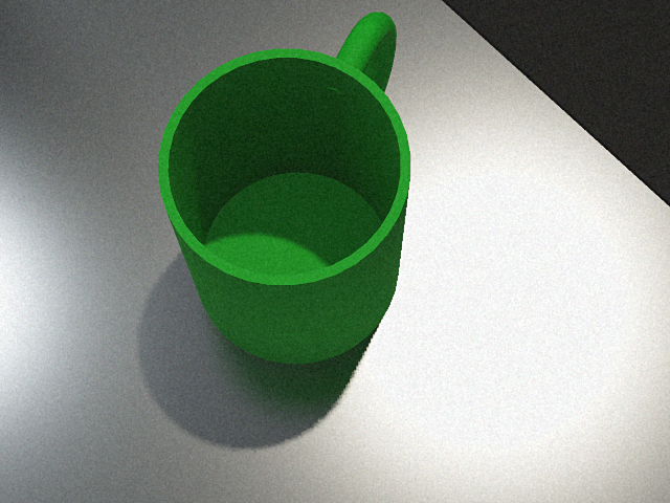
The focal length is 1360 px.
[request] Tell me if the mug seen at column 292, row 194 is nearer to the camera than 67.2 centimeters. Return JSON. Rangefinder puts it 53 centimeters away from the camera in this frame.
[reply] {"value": true}
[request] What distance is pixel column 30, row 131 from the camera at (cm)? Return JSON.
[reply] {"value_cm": 54.4}
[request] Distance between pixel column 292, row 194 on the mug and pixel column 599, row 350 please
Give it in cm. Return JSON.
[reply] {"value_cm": 13.2}
